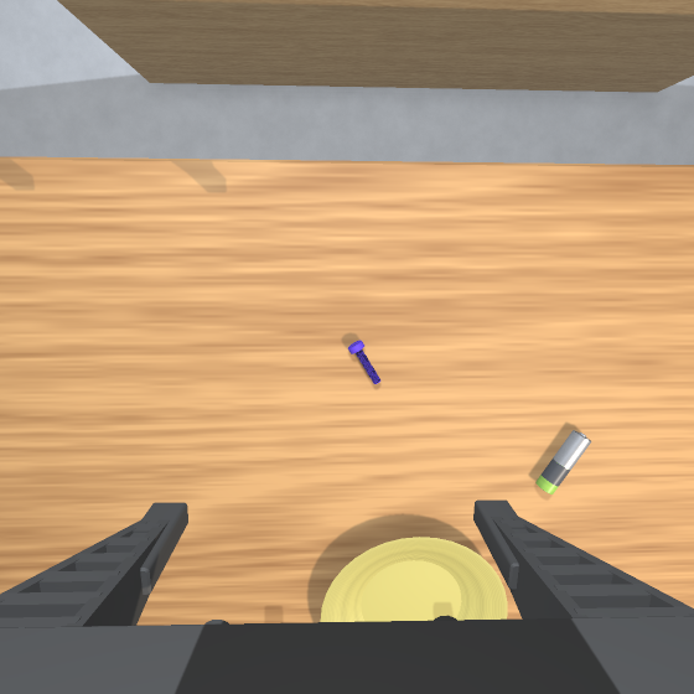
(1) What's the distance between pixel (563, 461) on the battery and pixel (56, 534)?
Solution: 15.4 inches
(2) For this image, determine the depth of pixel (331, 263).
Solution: 11.4 inches
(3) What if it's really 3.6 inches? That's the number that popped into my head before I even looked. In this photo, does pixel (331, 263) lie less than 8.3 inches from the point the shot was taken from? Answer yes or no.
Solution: no
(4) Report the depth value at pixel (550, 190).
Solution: 11.2 inches
